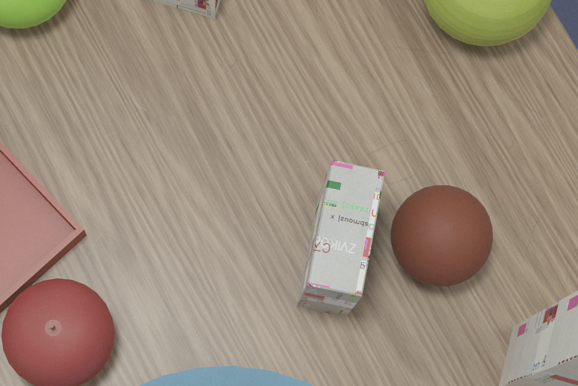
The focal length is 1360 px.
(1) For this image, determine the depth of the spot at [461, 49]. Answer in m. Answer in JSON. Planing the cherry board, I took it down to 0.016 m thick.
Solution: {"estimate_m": 0.81}
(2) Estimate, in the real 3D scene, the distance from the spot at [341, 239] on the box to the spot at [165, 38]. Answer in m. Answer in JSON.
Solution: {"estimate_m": 0.182}
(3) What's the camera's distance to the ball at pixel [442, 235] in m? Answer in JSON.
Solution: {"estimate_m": 0.726}
